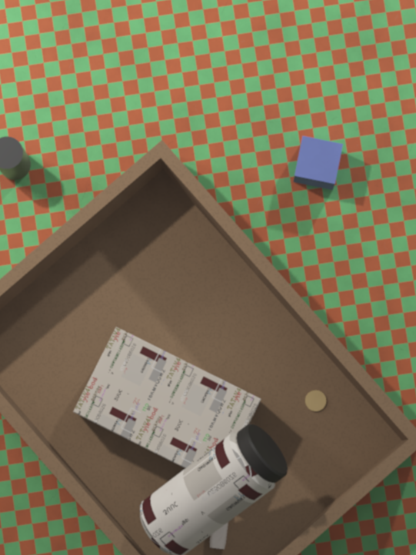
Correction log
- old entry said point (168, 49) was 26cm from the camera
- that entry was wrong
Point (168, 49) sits 199cm from the camera.
